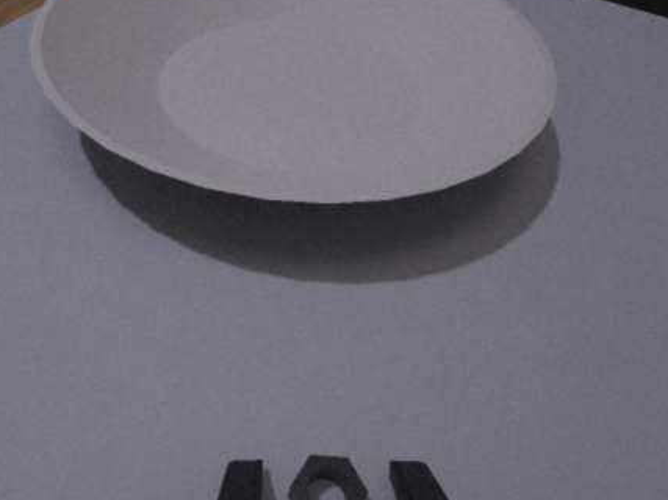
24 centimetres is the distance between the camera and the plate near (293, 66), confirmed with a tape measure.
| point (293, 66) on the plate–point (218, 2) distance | 5 centimetres |
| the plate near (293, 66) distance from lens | 24 centimetres |
